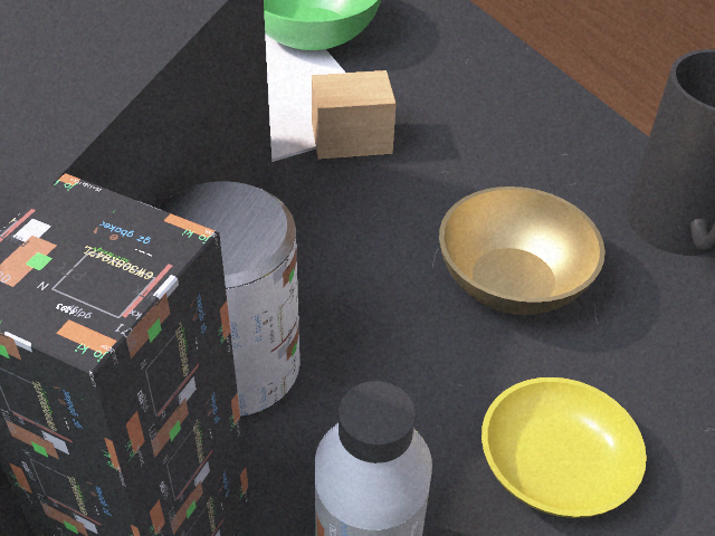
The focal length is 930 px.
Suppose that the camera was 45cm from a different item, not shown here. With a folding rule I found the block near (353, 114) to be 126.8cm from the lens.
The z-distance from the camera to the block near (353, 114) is 126.8cm.
